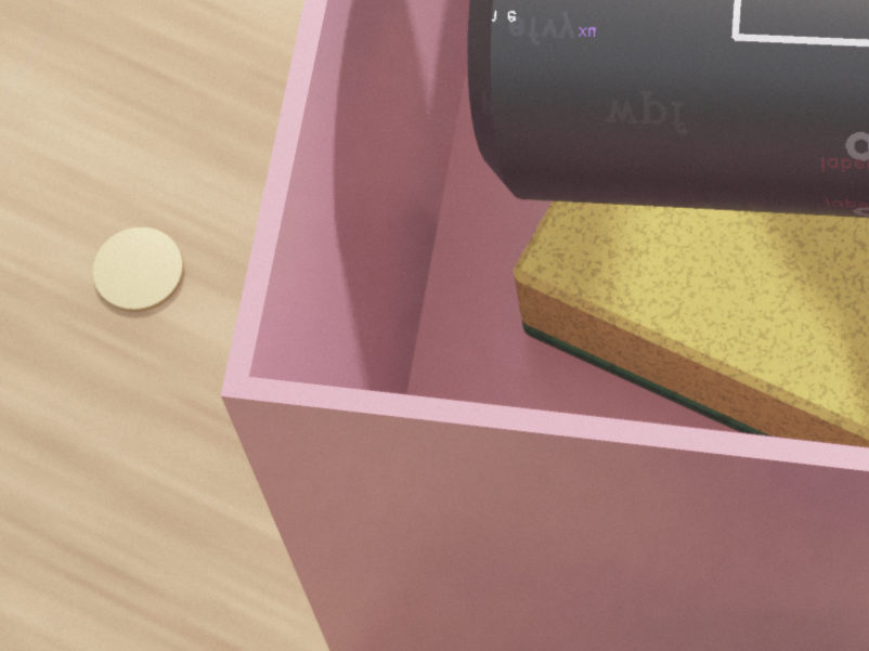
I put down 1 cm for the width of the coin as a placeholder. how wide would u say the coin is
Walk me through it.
Depth ≈ 72.6 cm
Opposite edges: (97, 289), (178, 249)
Size in pixels = √((178 - 97)² + (289 - 249)²) = 90 px
Focal length ≈ 2960 px
Actual size = depth · size in pixels / focal length = 72.6 · 90 / 2960 = 2.2 cm
